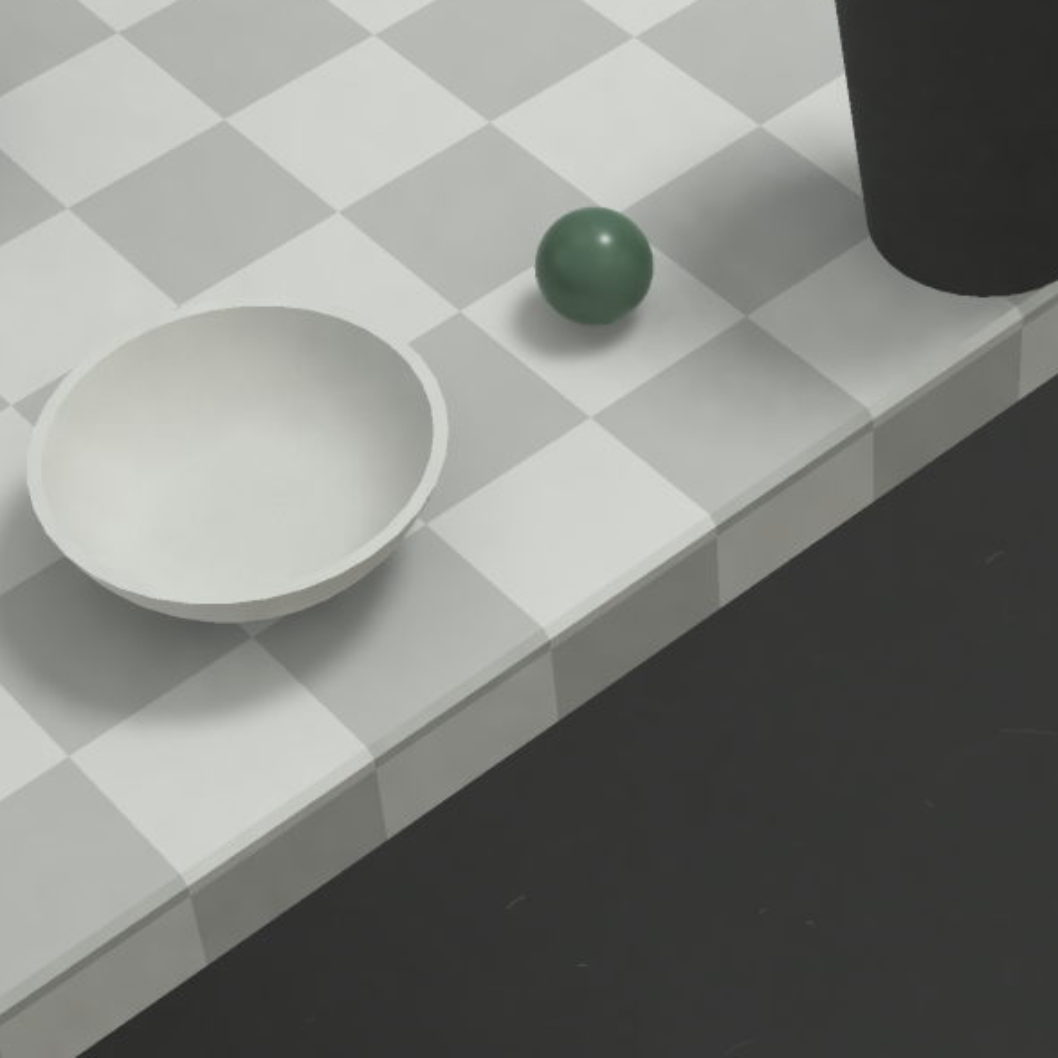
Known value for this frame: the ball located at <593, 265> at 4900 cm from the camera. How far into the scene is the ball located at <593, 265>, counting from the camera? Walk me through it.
4900 cm can't be right, so I'll go by the picture.
Physical size ≈ 2.5 cm
Endpoints: (536, 266), (653, 266)
Size in the image = 653 - 536 = 117 px
Focal length ≈ 3300 px
Depth = focal length * physical size / size in the image = 3300 * 2.5 / 117 = 70.5 cm
